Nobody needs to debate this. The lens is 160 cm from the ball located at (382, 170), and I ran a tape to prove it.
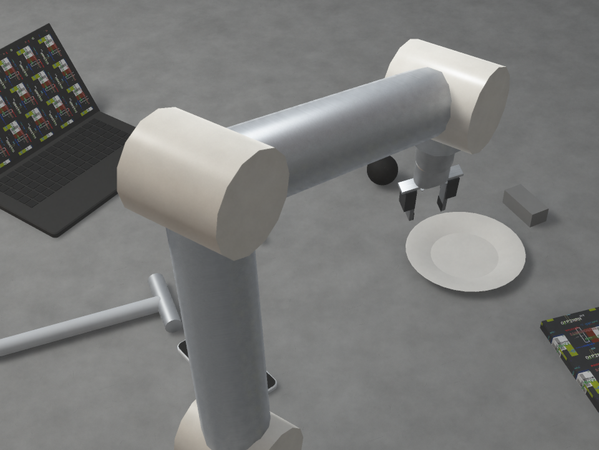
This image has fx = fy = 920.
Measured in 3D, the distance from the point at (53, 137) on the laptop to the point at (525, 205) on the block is 88 cm.
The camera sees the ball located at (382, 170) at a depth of 160 cm.
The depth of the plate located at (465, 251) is 149.6 cm.
